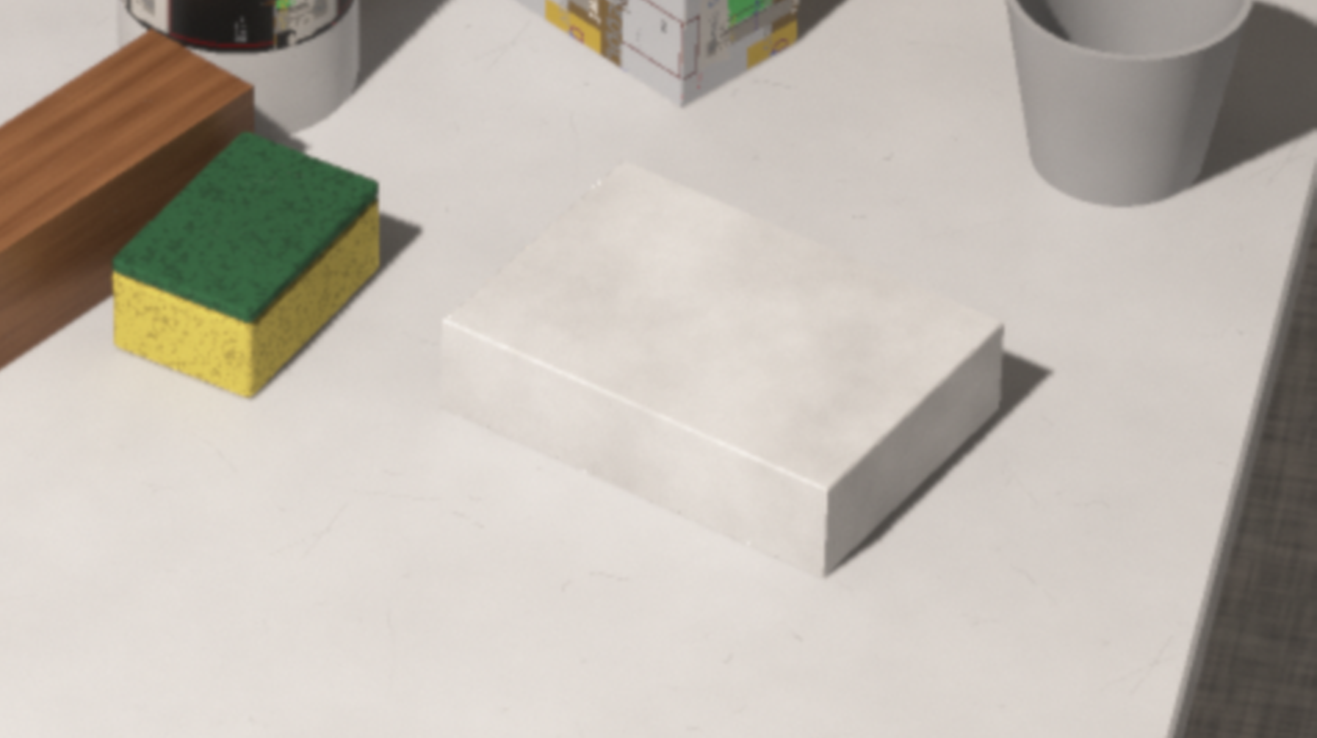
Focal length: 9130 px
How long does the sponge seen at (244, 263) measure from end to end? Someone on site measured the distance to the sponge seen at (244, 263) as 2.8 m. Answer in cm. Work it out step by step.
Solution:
Depth = 280.0 cm, as given
Endpoints: (152, 357), (341, 168)
Size in the image = sqrt((341 - 152)^2 + (357 - 168)^2) = 267 px
Actual size = depth * size in the image / focal length = 280.0 * 267 / 9130 = 8.2 cm
